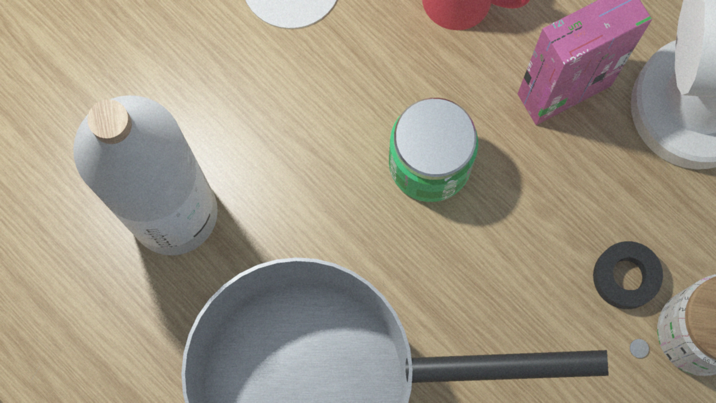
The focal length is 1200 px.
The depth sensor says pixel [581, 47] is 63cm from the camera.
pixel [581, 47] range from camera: 63cm
